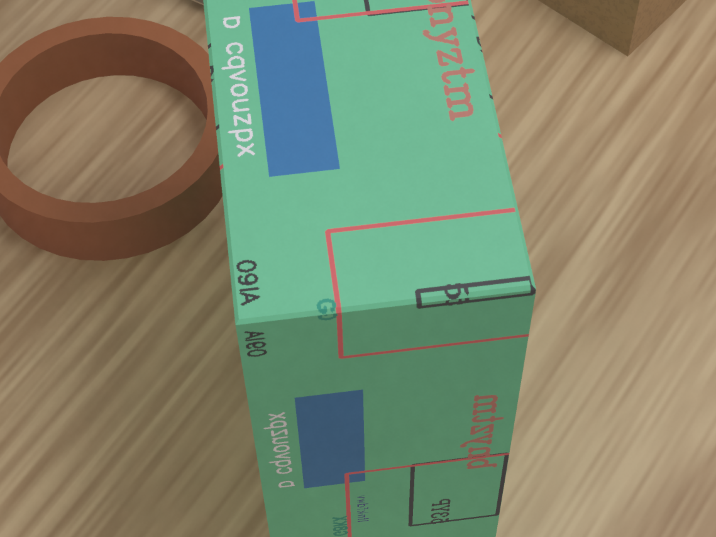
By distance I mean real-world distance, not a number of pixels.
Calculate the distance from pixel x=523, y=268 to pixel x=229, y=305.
Approx. 23.1 cm.

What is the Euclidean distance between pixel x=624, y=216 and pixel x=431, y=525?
Approx. 18.2 cm.

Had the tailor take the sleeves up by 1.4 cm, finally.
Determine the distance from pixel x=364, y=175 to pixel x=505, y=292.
Approx. 4 cm.

